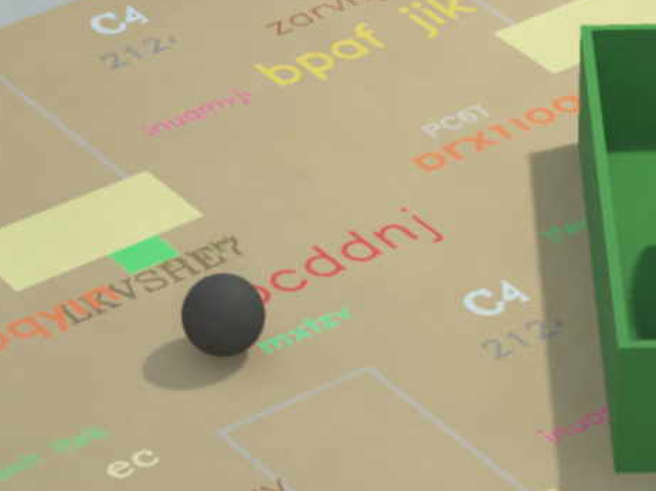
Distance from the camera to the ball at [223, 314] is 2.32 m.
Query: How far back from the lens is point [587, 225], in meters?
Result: 2.46 m
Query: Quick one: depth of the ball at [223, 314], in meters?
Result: 2.32 m
